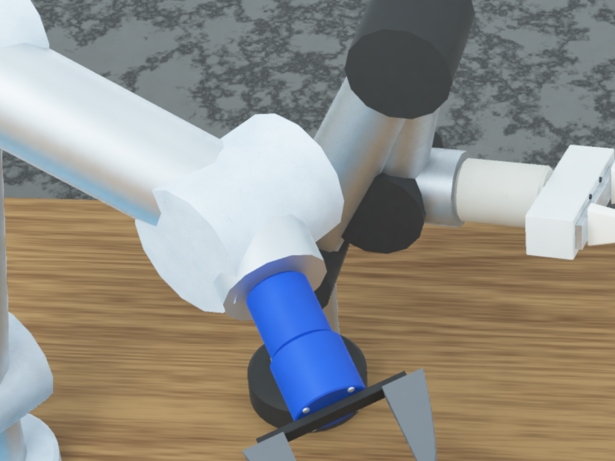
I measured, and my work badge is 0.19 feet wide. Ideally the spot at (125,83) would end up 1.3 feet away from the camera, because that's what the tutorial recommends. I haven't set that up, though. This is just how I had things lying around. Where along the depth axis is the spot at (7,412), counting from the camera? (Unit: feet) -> 5.5 feet
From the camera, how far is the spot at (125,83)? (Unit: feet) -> 12.6 feet
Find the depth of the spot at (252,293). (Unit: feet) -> 4.5 feet
